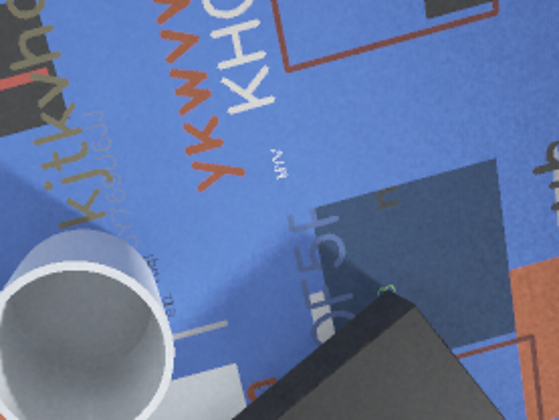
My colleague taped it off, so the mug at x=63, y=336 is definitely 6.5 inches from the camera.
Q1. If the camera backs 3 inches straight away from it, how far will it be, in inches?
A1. 9.5 inches

